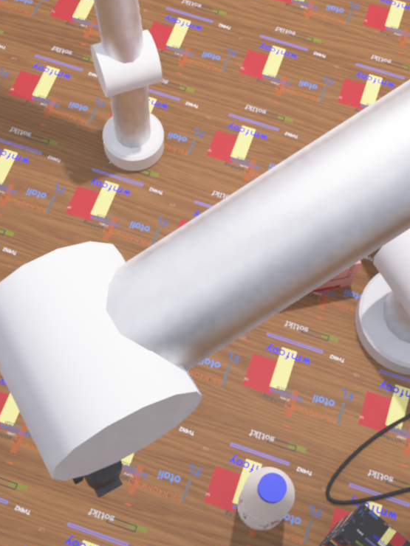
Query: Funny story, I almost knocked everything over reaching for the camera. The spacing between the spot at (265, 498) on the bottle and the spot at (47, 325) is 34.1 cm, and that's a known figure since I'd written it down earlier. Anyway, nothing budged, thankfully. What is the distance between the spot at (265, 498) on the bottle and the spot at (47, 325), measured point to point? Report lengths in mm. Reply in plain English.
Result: 341 mm
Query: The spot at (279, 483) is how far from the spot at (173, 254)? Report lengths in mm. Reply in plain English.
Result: 335 mm
